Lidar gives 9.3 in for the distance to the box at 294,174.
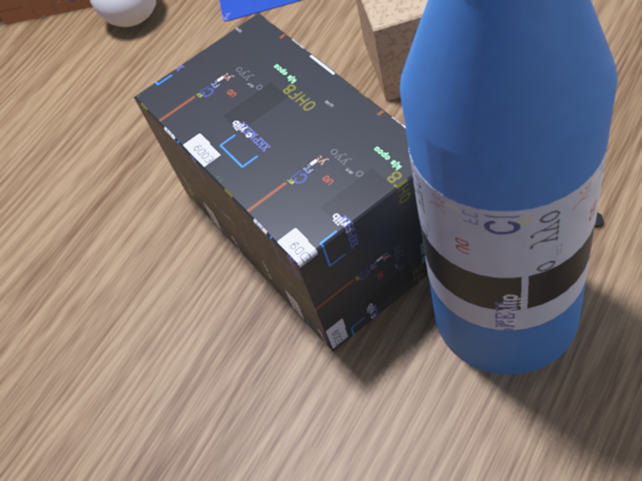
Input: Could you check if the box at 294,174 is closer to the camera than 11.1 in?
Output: yes
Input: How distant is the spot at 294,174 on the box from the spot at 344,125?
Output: I get 0.9 in.
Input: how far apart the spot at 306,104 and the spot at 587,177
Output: 4 in
